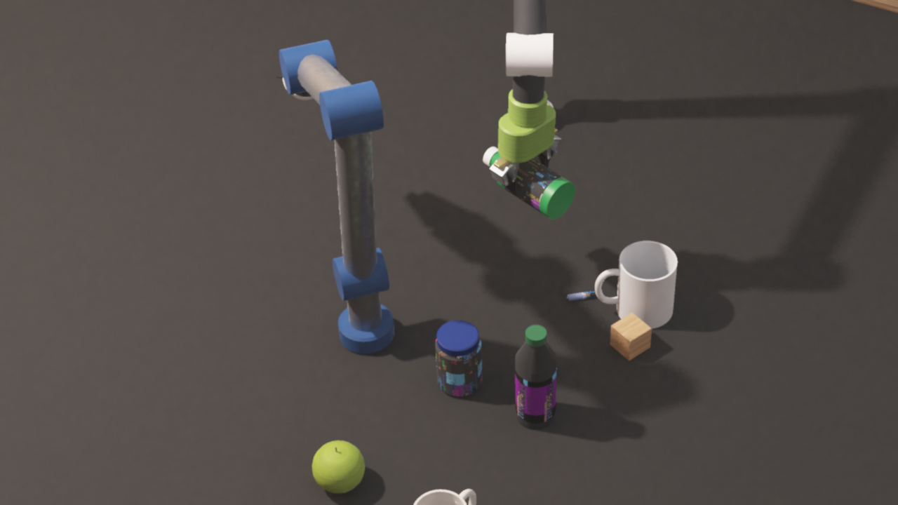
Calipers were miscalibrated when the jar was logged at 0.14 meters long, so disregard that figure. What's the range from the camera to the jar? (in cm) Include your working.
Actual size ~ 11.5 cm
Opposite edges: (457, 320), (460, 395)
Apparent size = sqrt((460 - 457)**2 + (395 - 320)**2) = 75 px
Focal length ~ 1580 px
Depth = focal length * actual size / apparent size = 1580 * 11.5 / 75 = 242.3 cm
